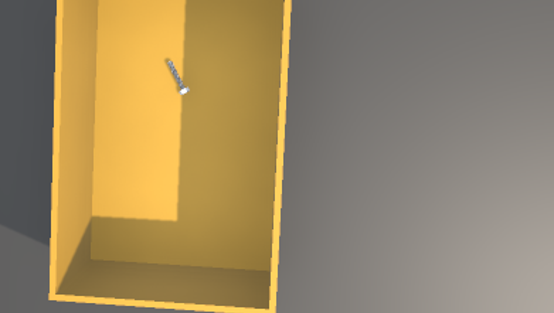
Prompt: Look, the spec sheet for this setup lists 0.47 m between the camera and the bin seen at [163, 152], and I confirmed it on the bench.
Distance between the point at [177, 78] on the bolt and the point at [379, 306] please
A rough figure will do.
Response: 0.16 m.

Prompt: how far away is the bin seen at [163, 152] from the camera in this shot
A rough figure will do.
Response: 0.47 m.

